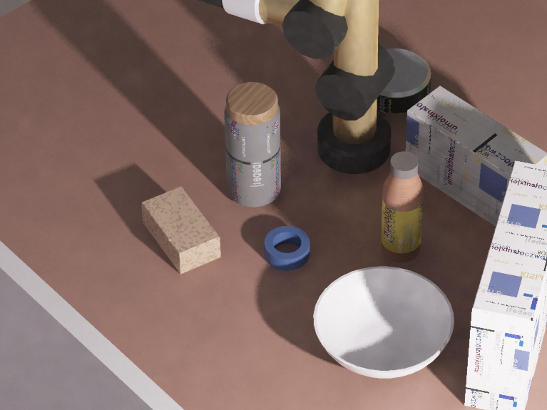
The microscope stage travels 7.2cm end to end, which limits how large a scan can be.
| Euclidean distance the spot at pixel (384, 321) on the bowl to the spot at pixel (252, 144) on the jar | 25cm |
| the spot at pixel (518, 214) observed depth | 239cm |
